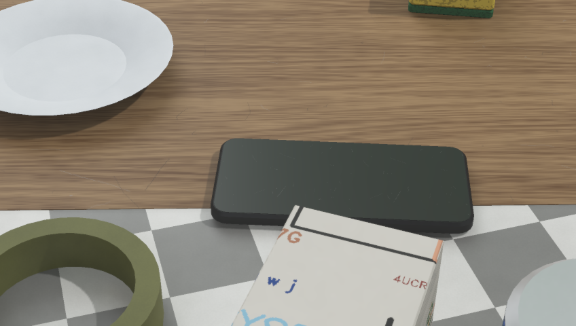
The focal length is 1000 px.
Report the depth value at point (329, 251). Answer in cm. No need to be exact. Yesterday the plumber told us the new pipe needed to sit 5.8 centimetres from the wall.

Depth: 40 centimetres.

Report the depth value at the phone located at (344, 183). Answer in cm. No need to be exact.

The camera is 56 centimetres from the phone located at (344, 183).

